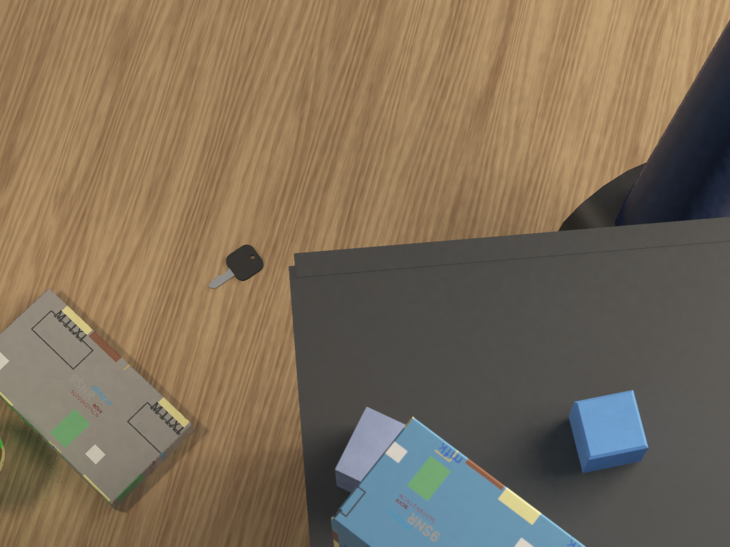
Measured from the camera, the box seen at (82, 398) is 143.8 centimeters away.
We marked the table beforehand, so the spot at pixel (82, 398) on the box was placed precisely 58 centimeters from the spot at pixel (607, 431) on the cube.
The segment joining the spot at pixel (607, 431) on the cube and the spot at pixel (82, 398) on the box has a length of 58 centimeters.
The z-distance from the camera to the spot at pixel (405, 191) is 151.4 centimeters.
